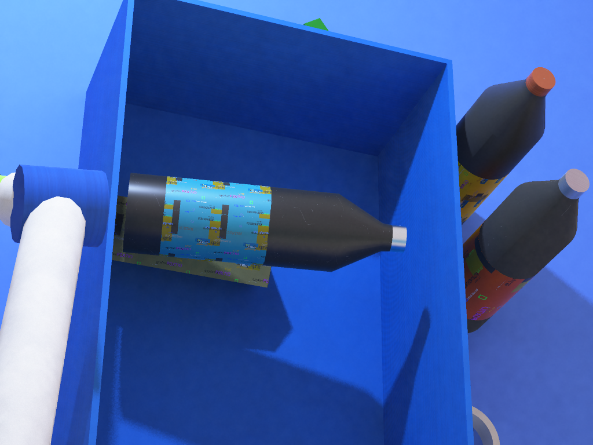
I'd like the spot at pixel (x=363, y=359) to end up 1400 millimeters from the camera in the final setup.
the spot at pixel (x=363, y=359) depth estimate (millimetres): 1740
